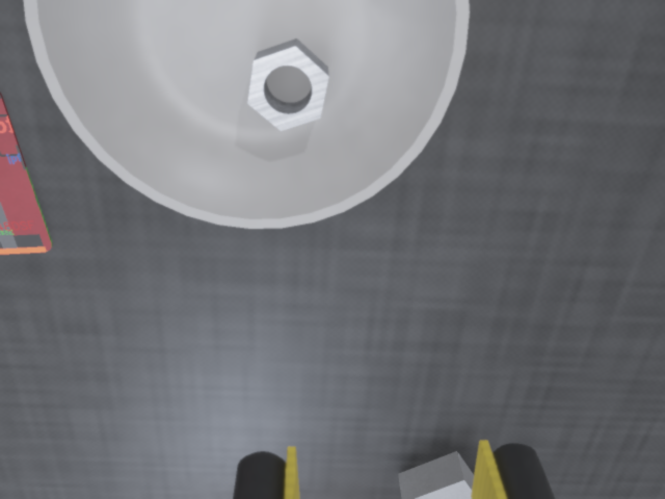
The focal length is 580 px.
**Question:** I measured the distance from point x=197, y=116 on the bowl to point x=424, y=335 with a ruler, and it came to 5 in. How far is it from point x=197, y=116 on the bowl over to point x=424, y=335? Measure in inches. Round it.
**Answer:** 5 in

